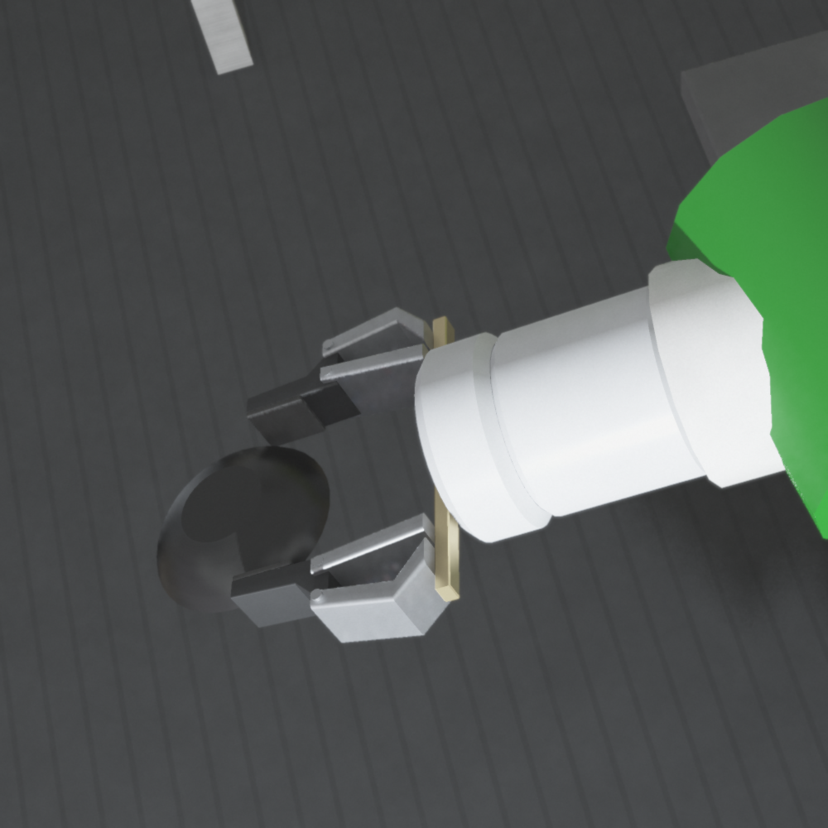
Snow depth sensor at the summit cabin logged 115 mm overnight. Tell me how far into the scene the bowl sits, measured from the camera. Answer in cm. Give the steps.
Real size ~ 7.8 cm
Edge pixels: (161, 580), (320, 467)
Apparent size = sqrt((320 - 161)**2 + (580 - 467)**2) = 195 px
Focal length ~ 1760 px
Depth = focal length * real size / apparent size = 1760 * 7.8 / 195 = 70.4 cm
